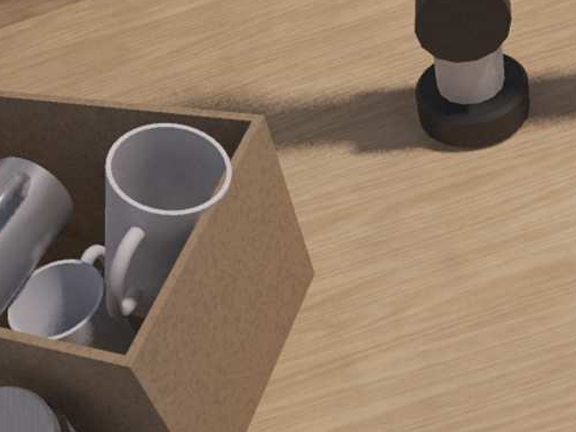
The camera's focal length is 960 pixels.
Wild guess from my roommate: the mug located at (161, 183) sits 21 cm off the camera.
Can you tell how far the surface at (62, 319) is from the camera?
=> 72.7 cm
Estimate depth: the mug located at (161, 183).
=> 66 cm
